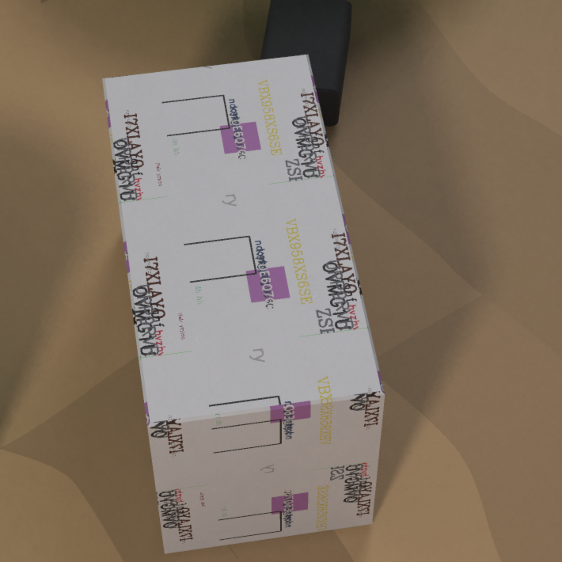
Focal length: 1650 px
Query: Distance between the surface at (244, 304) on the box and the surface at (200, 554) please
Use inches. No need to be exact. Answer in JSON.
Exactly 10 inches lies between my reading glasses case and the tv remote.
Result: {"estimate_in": 3}
